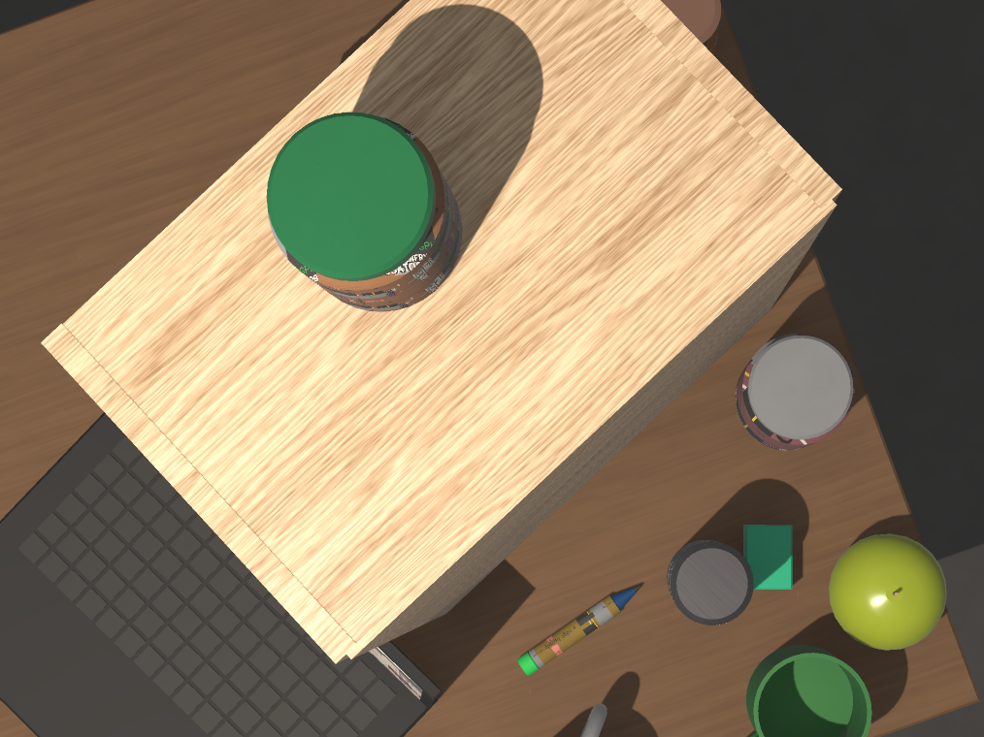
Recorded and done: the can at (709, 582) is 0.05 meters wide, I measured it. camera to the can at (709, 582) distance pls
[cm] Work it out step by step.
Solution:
Actual size = 5.0 cm (as stated)
Edge pixels: (667, 582), (753, 582)
Size in the image = 753 - 667 = 86 px
Focal length: about 2030 px
Distance from the camera = focal length * actual size / size in the image = 2030 * 5.0 / 86 = 118.0 cm
